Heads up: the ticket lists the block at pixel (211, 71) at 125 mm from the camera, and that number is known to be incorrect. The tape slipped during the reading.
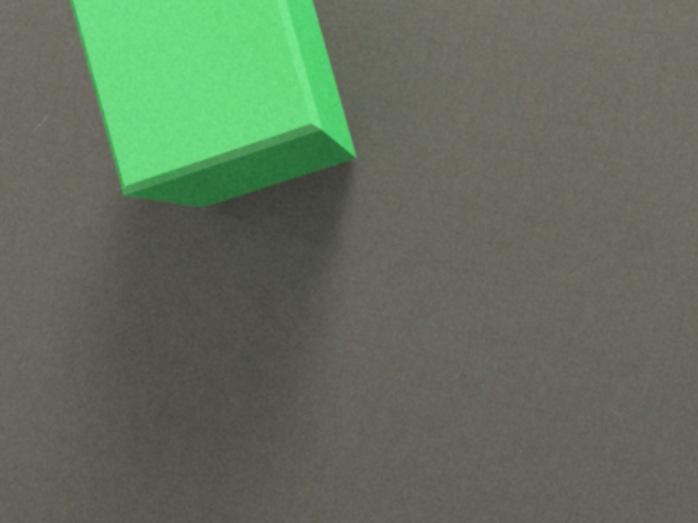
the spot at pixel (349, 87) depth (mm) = 173
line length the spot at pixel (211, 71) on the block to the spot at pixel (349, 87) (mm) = 51
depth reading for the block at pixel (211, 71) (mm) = 132
